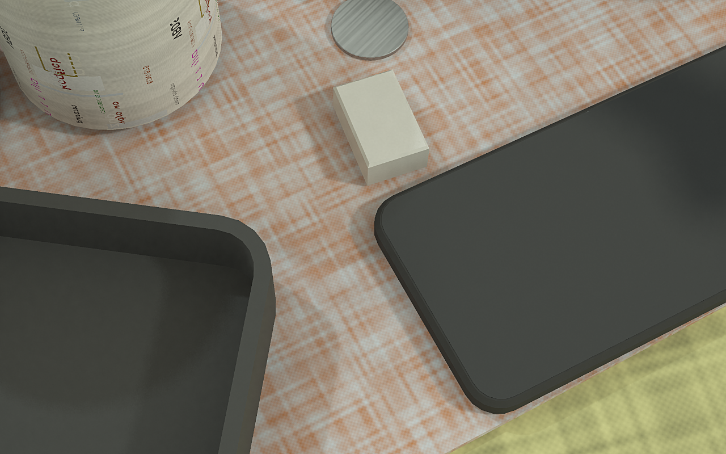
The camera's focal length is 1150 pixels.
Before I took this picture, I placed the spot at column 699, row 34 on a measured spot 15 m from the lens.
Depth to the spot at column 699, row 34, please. About 15 inches, going by the photo. Is 15 m a typo?
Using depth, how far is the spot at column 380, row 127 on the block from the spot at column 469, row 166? 1 inch
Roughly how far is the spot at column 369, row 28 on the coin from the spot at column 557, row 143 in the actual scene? 3 inches
